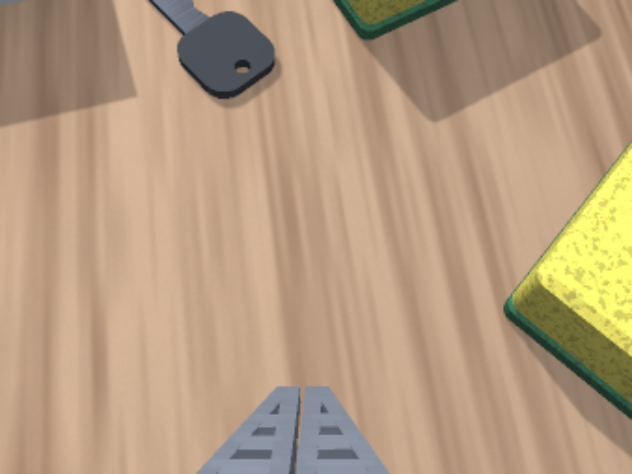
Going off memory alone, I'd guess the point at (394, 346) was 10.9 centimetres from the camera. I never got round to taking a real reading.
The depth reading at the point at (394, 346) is 16.3 centimetres.
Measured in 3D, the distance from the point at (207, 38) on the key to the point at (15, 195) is 5.8 centimetres.
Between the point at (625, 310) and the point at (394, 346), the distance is 4.9 centimetres.
